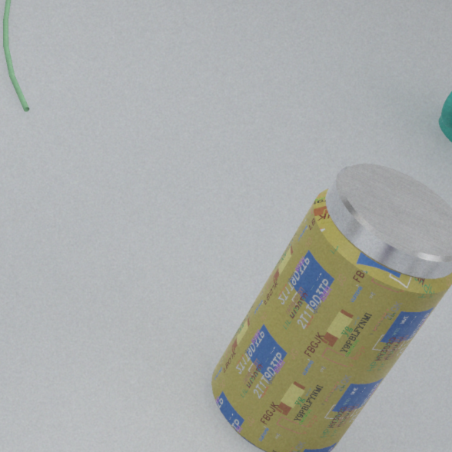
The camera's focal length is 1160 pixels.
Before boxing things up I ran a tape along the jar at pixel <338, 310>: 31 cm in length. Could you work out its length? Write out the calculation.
Physical size = 31.0 cm (your figure)
So the length is 31.0 cm.
